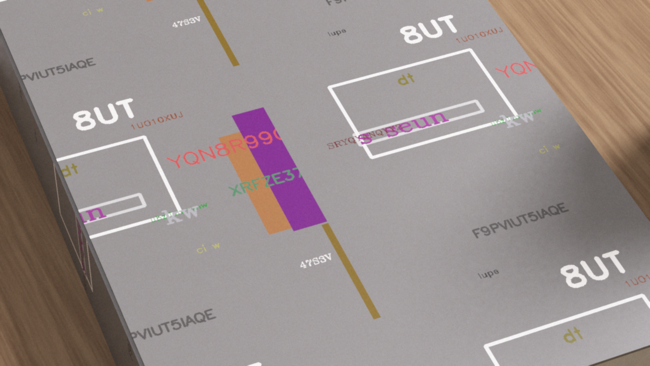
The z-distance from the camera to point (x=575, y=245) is 47 cm.
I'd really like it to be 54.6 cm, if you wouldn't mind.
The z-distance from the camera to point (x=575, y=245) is 47 cm.
